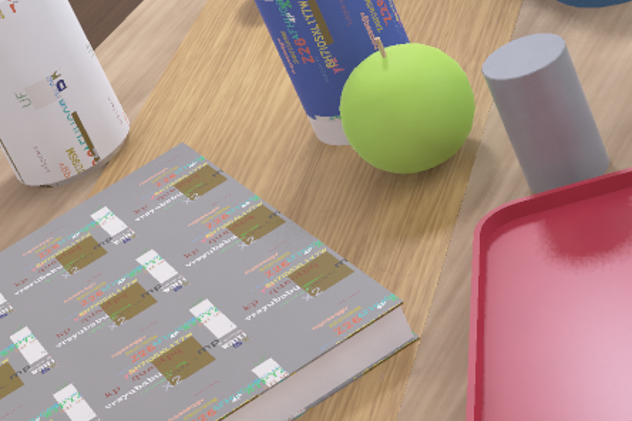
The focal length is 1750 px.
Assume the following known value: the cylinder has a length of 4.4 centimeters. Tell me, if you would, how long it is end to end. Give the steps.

Real size ≈ 4.4 cm (from the question)
There's nothing to calculate: the length is 4.4 cm.
